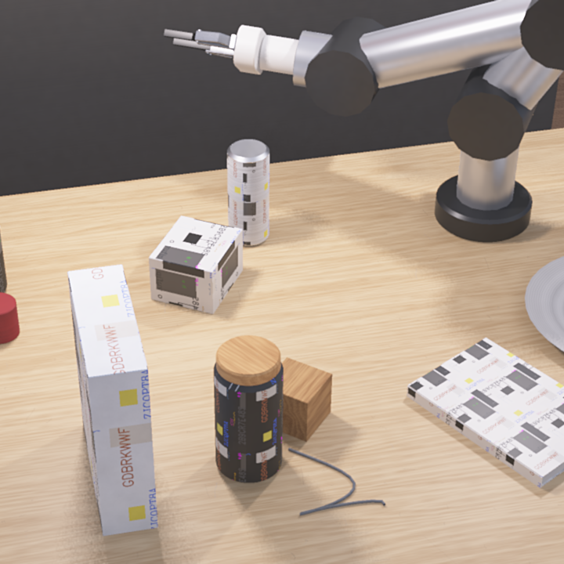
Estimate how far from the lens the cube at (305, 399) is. Roughly 5 ft.
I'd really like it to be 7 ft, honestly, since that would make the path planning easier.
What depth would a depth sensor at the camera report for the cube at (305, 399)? Roughly 5 ft.
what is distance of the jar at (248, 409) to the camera Roughly 4 ft.
